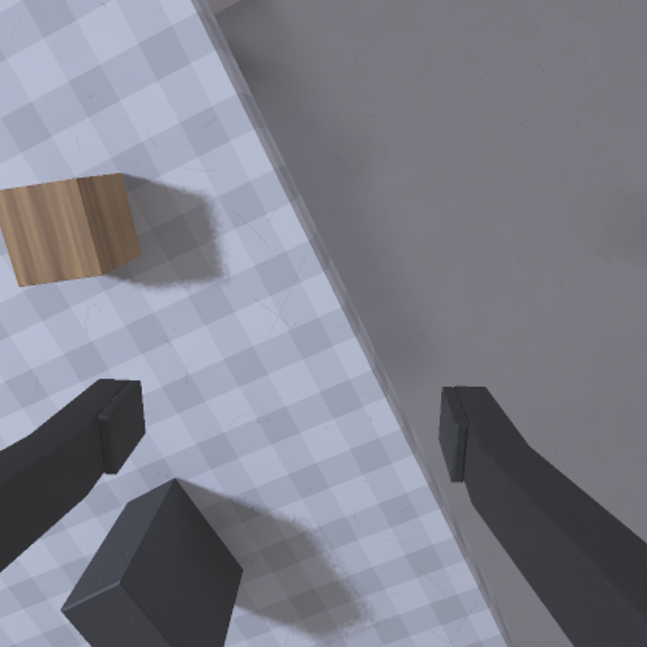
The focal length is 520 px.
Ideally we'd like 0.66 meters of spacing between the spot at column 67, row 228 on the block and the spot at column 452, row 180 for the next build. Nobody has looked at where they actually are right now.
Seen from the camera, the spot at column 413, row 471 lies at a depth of 0.26 meters.
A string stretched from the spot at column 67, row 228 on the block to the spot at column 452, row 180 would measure 0.77 meters.
